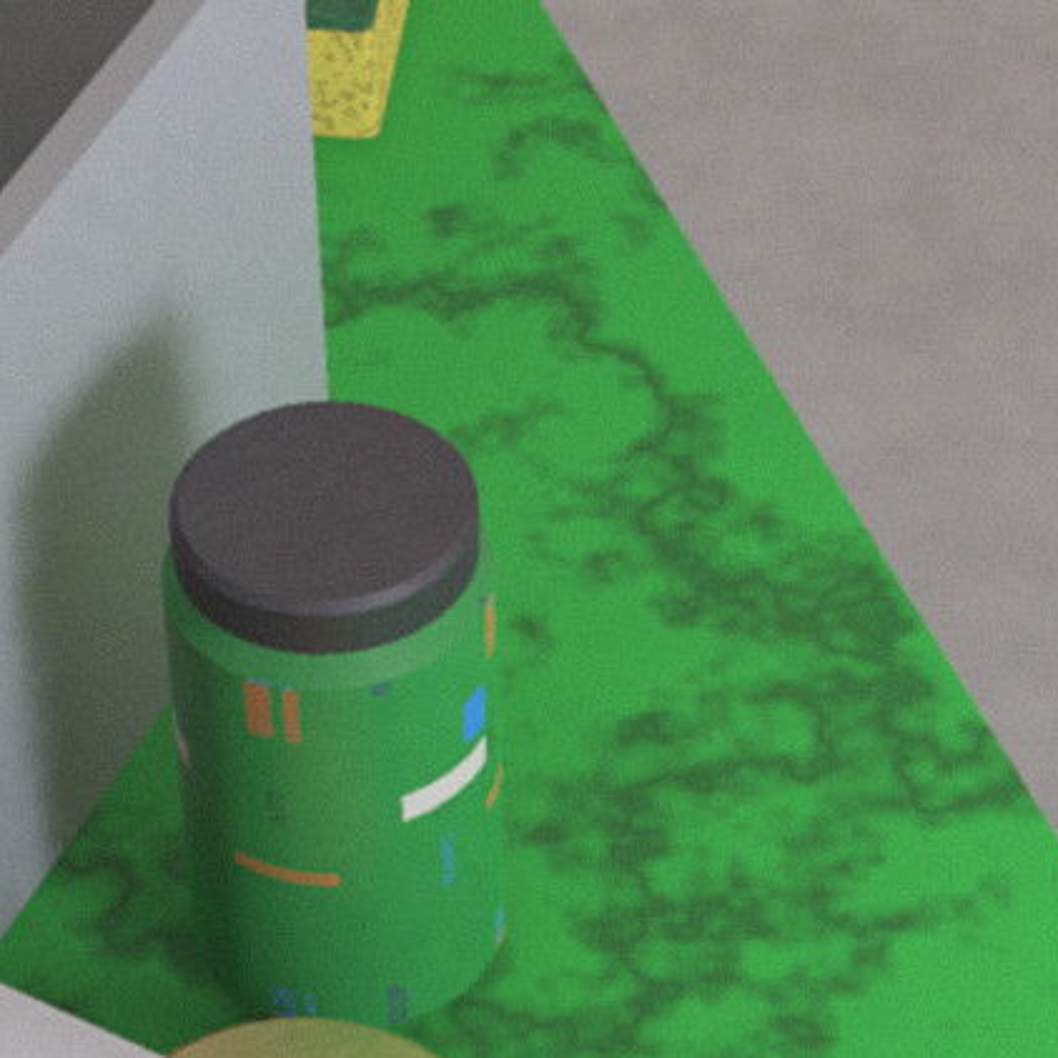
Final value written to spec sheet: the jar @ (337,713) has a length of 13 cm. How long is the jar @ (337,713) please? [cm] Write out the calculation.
True span ~ 13.0 cm (your figure)
No estimate is needed, so the answer is 13.0 cm.
